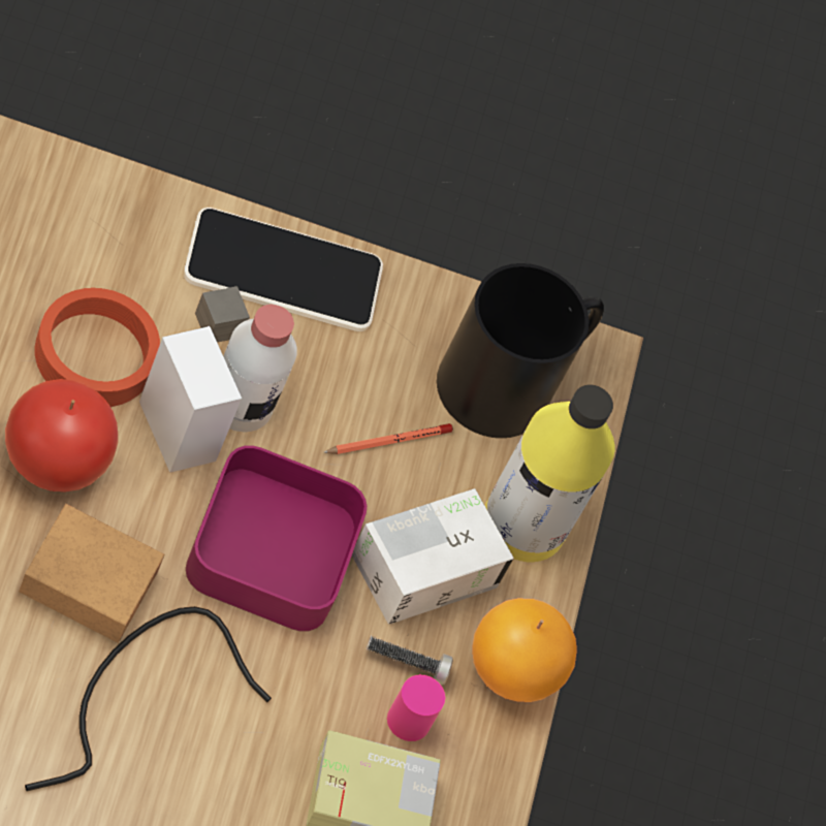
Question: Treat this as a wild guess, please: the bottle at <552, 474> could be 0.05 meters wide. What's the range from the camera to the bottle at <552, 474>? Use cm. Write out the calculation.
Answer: Real span ≈ 6.5 cm
Edge pixels: (515, 448), (592, 493)
Span in pixels = sqrt((592 - 515)^2 + (493 - 448)^2) = 89 px
Focal length ≈ 3510 px
Depth = focal length * real span / span in pixels = 3510 * 6.5 / 89 = 256.3 cm
